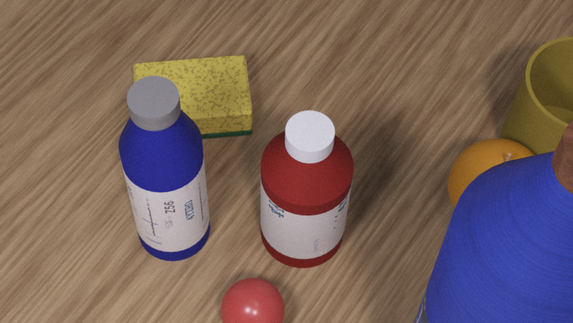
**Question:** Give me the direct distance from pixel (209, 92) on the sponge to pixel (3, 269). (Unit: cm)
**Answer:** 19.4

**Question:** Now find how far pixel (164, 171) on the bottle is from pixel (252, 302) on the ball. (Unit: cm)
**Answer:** 10.6

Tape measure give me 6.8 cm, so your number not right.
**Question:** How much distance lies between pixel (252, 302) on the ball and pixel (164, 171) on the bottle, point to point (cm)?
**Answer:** 6.8

